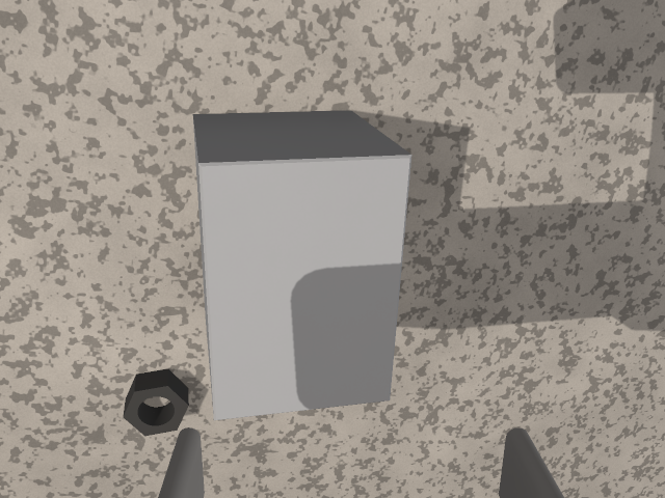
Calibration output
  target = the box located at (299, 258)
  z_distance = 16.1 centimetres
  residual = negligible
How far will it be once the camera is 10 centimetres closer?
6.1 centimetres
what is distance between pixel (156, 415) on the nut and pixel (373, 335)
11.2 centimetres
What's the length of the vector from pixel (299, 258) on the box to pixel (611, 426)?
22.9 centimetres
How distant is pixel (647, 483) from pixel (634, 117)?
21.1 centimetres
